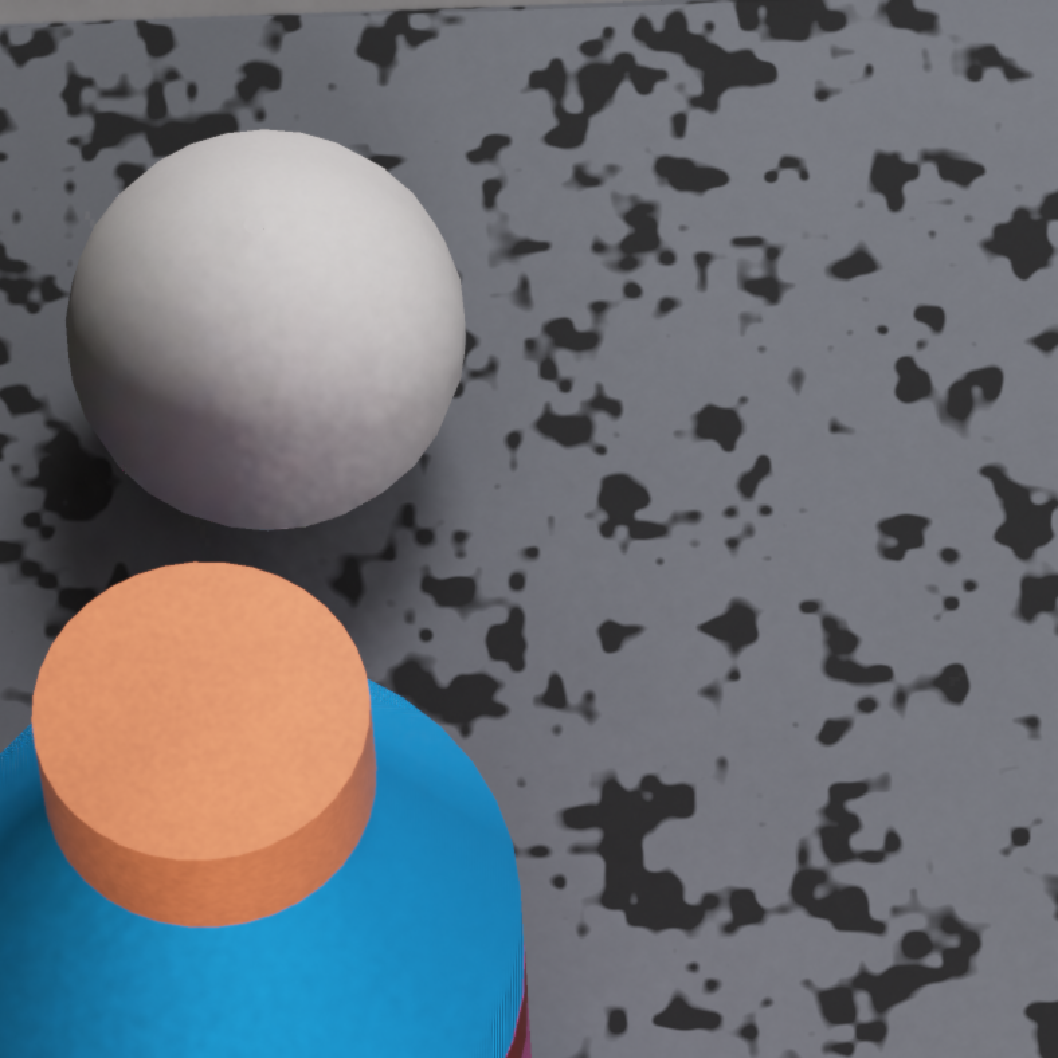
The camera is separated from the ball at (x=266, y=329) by 79 cm.
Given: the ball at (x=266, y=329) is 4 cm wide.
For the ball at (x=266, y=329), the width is 4 cm.
